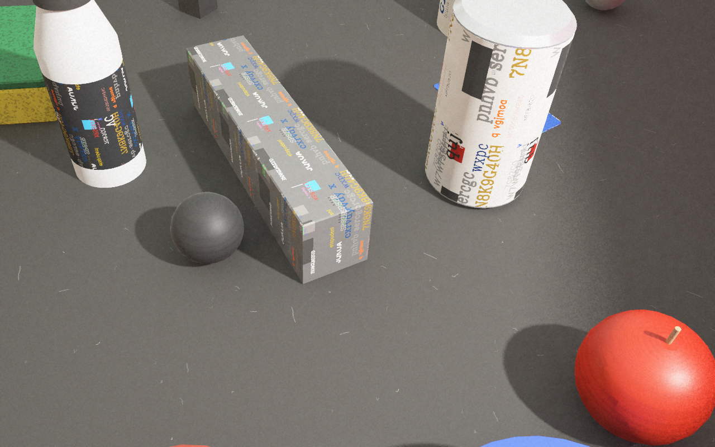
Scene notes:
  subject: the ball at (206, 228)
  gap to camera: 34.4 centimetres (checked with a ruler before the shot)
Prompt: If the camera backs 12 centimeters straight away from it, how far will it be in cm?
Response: 46.4 centimeters

